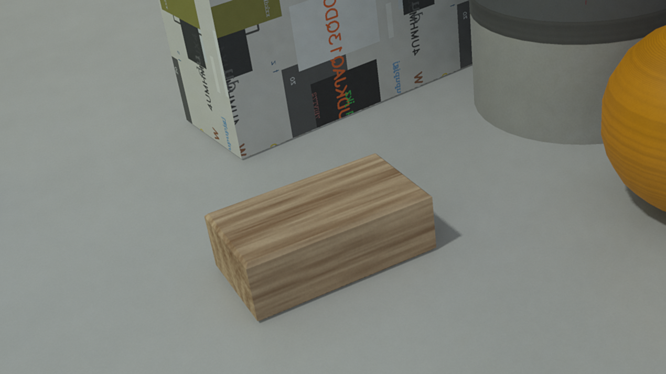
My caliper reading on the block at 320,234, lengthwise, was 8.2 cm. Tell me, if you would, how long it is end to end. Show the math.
Real size ≈ 8.2 cm (given)
No estimate is needed, so the answer is 8.2 cm.
